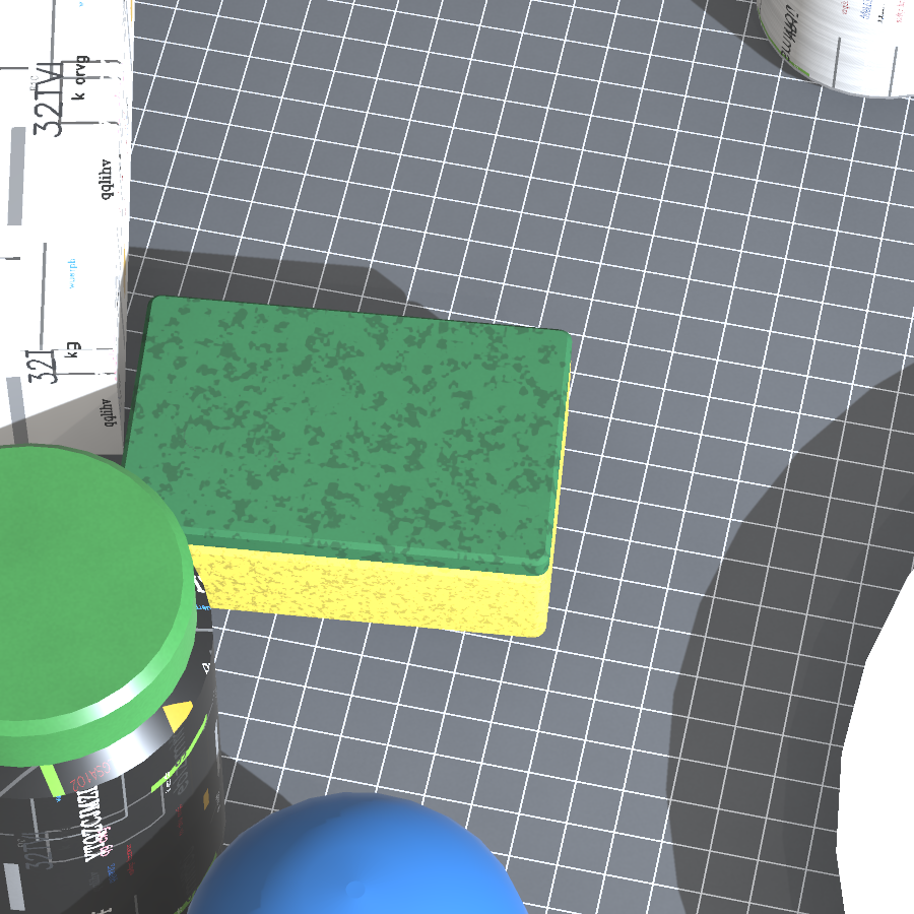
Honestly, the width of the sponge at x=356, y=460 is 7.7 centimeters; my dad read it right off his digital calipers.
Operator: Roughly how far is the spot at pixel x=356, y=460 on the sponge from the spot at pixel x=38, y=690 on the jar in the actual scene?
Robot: About 11.1 centimeters
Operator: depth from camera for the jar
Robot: About 71.2 centimeters
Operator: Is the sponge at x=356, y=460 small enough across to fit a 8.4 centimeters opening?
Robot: Yes
